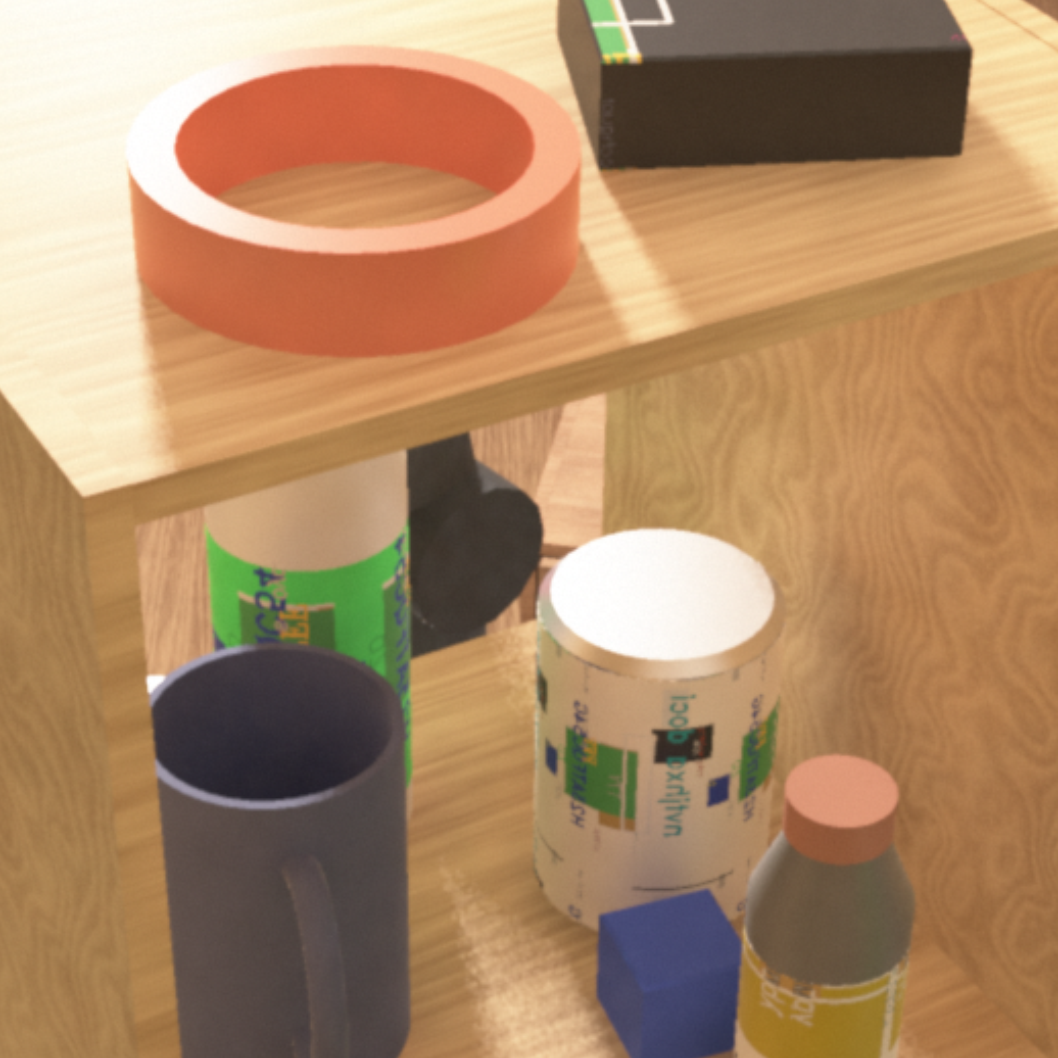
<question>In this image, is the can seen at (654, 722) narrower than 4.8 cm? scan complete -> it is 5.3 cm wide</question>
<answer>No</answer>
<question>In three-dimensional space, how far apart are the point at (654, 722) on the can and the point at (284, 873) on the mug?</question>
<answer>It comes to 9.2 cm.</answer>
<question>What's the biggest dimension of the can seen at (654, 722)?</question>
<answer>8.3 cm.</answer>
